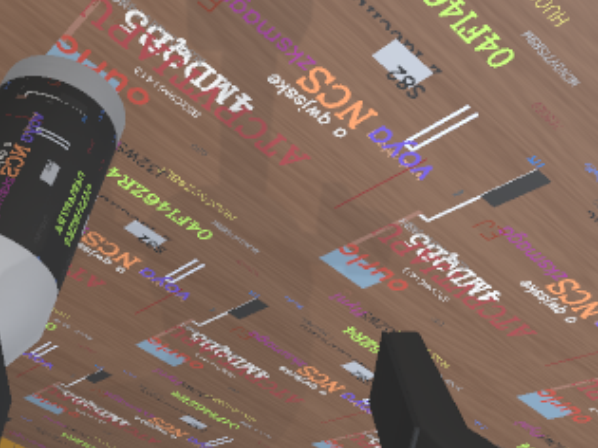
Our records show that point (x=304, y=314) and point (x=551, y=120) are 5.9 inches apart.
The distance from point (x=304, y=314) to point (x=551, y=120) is 5.9 inches.
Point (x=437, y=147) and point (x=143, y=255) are 5.6 inches apart.
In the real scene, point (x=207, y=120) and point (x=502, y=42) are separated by 3.8 inches, point to point.
